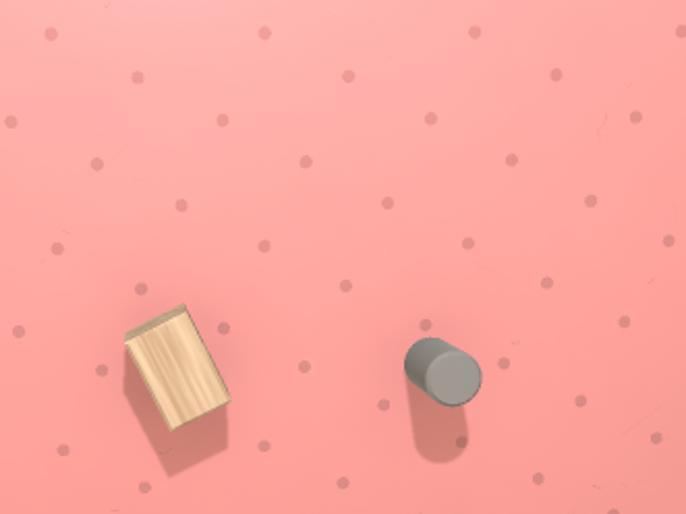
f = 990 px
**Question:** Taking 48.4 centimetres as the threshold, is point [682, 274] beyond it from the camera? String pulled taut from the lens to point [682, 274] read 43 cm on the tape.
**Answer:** nope

